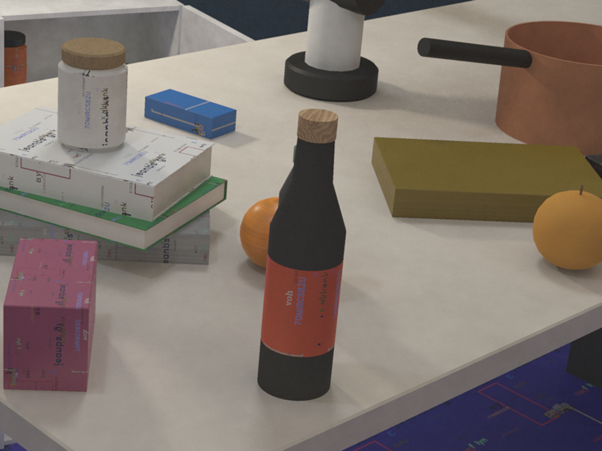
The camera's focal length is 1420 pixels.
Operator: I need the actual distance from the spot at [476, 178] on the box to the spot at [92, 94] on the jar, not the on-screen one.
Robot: Around 0.443 m.
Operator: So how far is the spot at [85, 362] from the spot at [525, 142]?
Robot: Around 0.813 m.
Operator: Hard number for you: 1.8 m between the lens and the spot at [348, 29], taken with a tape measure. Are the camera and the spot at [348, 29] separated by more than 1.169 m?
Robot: Yep.
